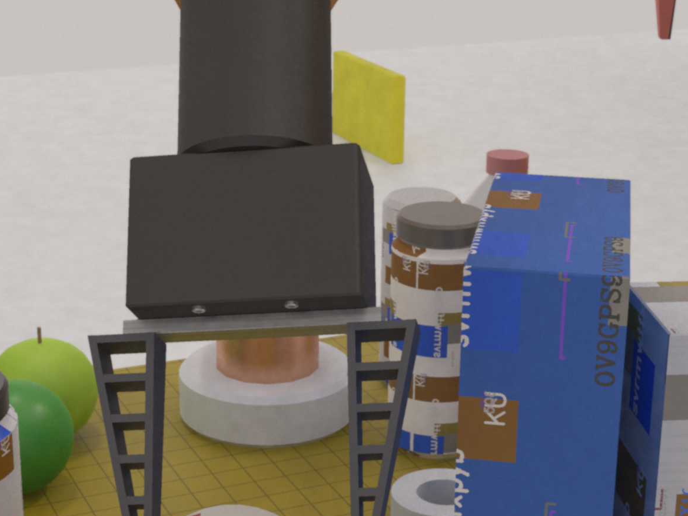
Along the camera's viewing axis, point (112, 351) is 57.5 cm out.
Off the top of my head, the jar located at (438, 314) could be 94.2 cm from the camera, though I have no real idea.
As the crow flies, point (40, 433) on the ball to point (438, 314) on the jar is 24.1 cm.
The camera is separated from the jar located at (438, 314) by 90.8 cm.
